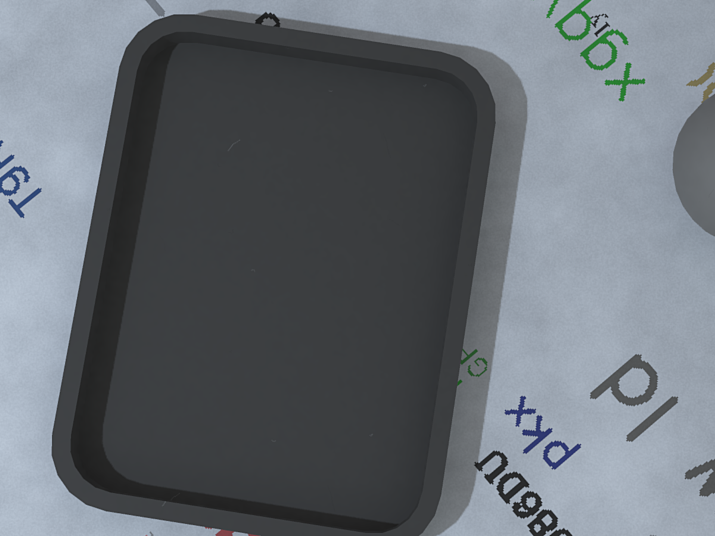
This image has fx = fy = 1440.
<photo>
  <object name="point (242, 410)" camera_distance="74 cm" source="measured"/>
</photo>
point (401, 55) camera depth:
74.5 cm.
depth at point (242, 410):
74 cm.
